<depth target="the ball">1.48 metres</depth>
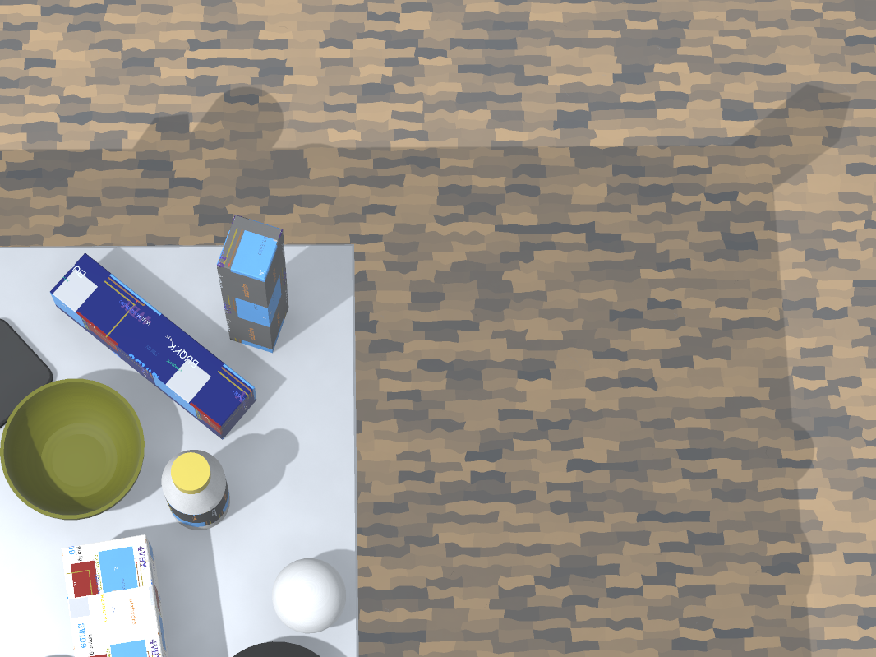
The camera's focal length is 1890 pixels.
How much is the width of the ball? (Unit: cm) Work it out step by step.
Distance from the camera = 148.0 cm (your figure)
Endpoints: (272, 595), (345, 595)
Size in pixels = 345 - 272 = 73 px
Physical size = distance from the camera * size in pixels / focal length = 148.0 * 73 / 1890 = 5.7 cm
